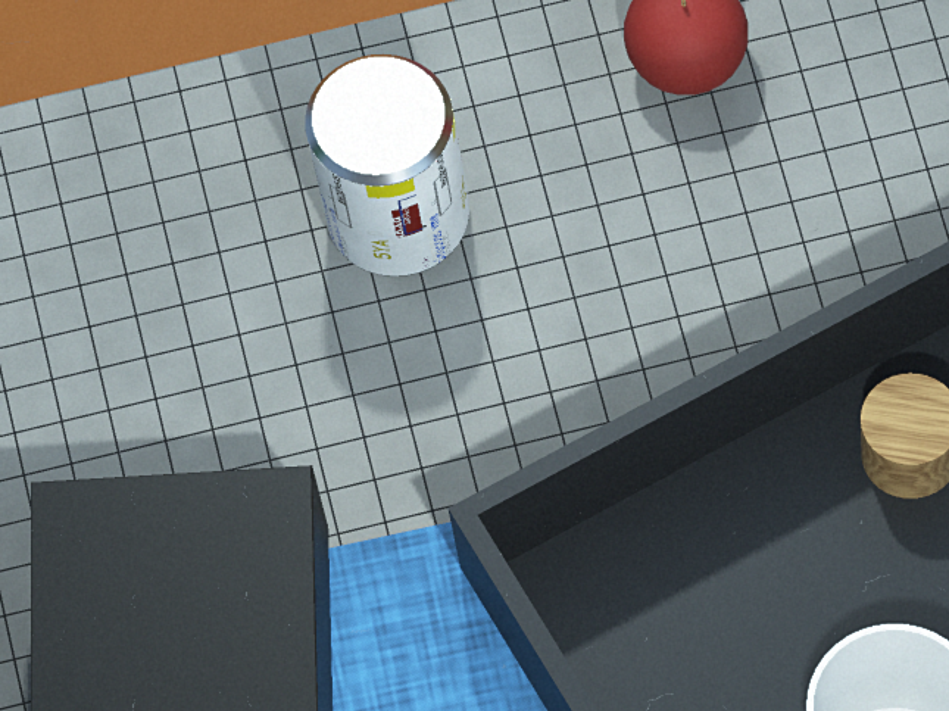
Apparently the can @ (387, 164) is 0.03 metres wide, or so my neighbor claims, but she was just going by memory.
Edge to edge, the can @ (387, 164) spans 0.07 metres.
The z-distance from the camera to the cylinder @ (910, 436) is 2.51 metres.
